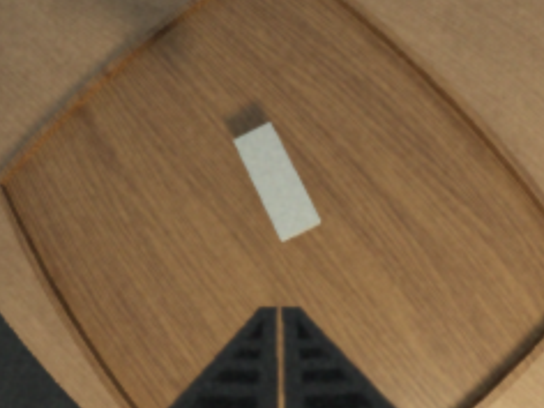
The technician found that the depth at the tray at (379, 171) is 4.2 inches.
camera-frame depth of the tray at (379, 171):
4.2 inches
